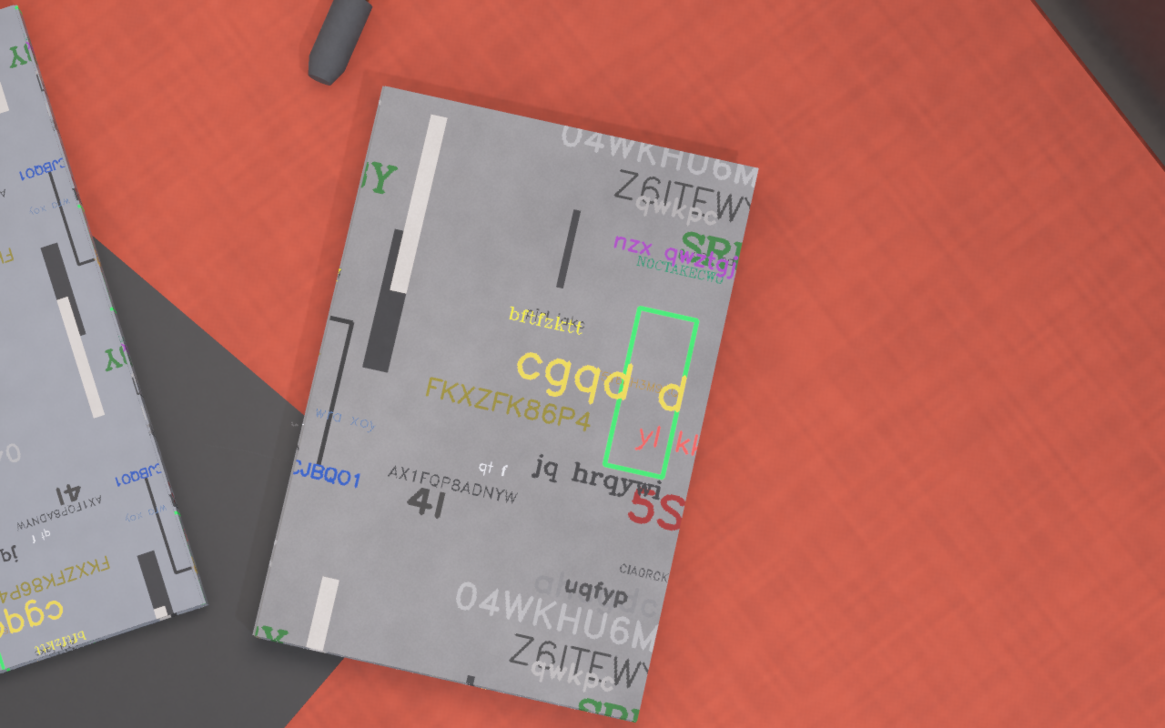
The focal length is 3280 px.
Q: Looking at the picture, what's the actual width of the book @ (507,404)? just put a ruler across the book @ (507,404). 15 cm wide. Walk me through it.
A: Real size: about 15.0 cm (your figure)
So the width is 15.0 cm.
